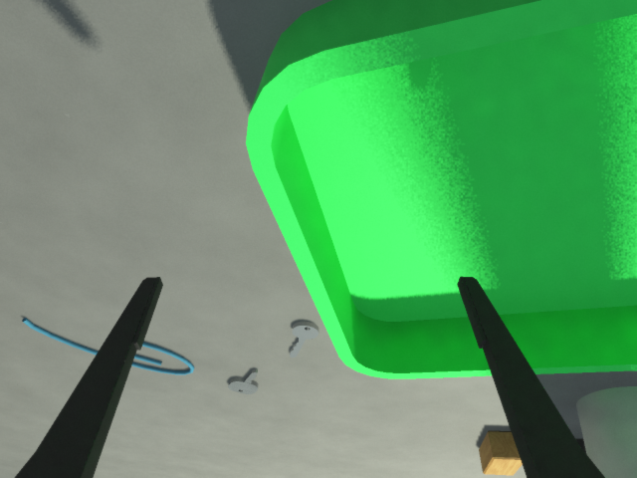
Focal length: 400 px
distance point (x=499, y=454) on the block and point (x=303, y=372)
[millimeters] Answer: My estimate is 215 mm.
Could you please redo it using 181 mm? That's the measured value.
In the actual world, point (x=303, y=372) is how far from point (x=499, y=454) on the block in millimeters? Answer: It comes to 181 mm.
